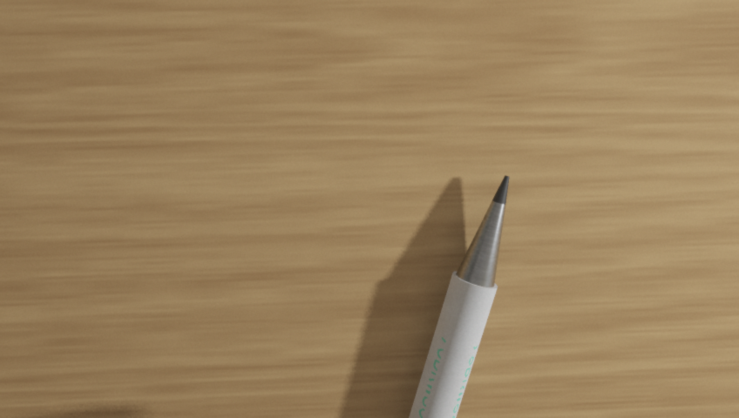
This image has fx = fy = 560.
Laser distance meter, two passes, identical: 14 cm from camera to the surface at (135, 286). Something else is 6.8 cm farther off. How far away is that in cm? That would be 20.8 cm.
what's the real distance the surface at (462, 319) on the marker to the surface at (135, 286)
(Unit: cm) Going straight from the surface at (462, 319) on the marker to the surface at (135, 286) covers 8.2 cm.
